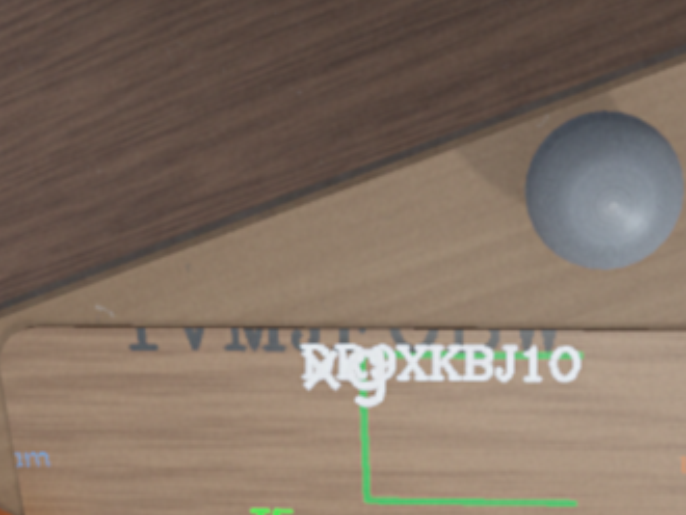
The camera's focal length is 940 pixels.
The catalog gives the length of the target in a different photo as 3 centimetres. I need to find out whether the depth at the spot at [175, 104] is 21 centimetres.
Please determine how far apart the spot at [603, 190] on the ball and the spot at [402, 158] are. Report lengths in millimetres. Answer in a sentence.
I get 67 mm.
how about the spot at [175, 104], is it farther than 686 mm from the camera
yes
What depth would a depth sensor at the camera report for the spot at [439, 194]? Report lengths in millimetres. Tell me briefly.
Estimated at 261 mm.
